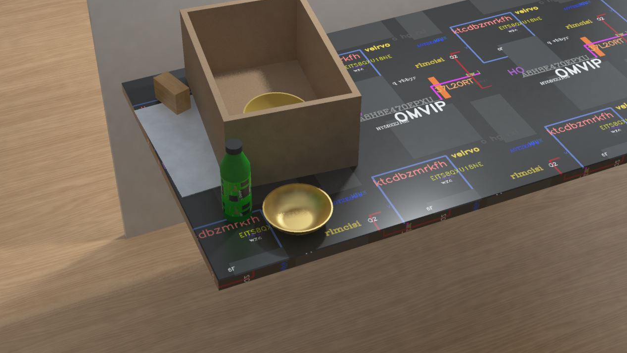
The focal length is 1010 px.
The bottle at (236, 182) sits 178 cm from the camera.
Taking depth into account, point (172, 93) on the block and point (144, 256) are 76 cm apart.
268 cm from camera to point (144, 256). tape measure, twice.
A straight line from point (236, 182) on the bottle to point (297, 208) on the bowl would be 15 cm long.
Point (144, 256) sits 268 cm from the camera.
